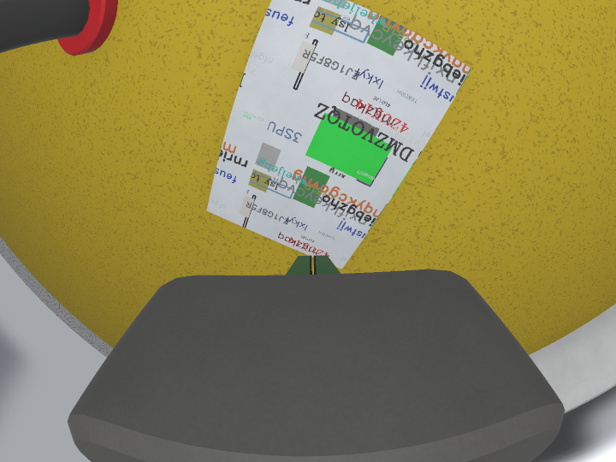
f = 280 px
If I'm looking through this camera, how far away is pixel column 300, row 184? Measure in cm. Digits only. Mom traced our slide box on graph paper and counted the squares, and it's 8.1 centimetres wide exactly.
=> 23.3
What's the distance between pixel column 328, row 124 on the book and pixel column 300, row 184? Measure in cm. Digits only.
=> 5.8
